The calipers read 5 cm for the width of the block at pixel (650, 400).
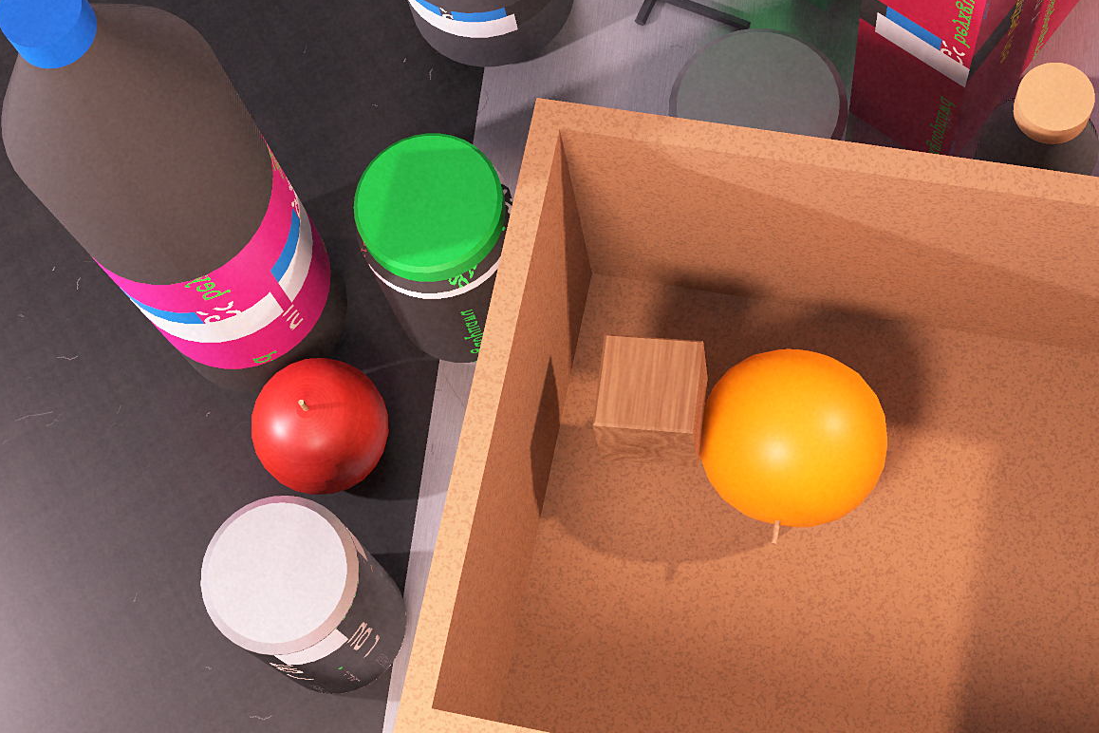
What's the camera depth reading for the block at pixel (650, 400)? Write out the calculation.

Physical size ~ 5.0 cm (as stated)
Opposite edges: (596, 395), (704, 405)
Apparent size = sqrt((704 - 596)**2 + (405 - 395)**2) = 108 px
Focal length ~ 1890 px
Distance = focal length * physical size / apparent size = 1890 * 5.0 / 108 = 87.5 cm
